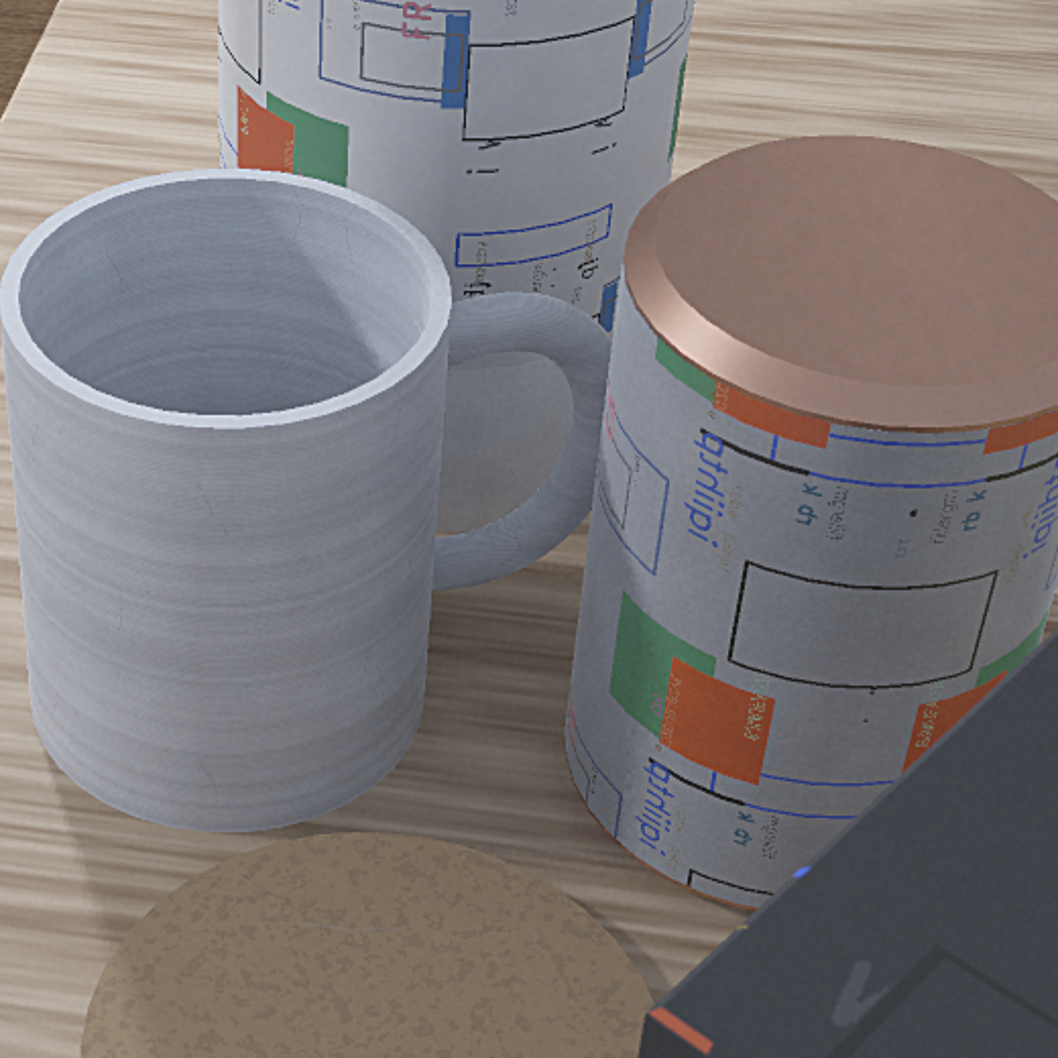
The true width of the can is 7.2cm.
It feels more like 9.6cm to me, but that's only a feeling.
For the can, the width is 7.2cm.
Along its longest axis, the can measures 12.6cm.
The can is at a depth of 33.9cm.
